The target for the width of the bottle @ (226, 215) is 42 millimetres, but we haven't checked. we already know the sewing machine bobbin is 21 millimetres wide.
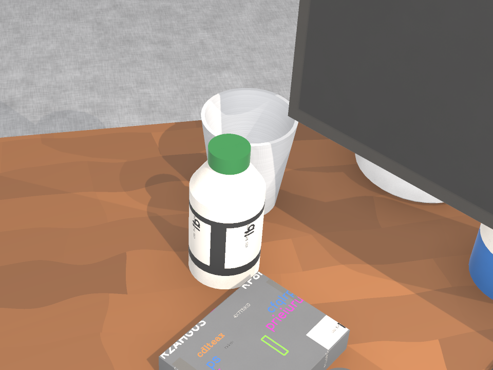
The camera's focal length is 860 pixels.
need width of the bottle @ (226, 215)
54 millimetres.
